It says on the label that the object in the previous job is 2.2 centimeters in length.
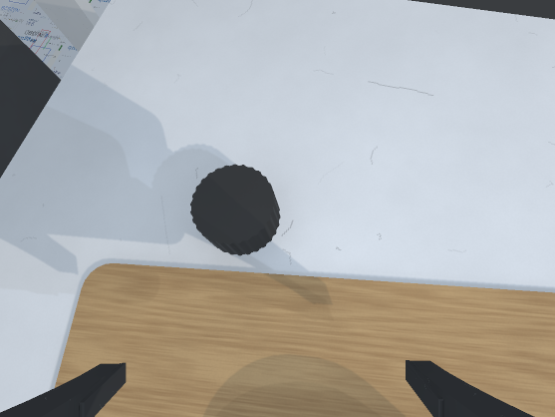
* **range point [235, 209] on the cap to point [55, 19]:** 137.6 centimeters.
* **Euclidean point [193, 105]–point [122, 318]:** 12.5 centimeters.
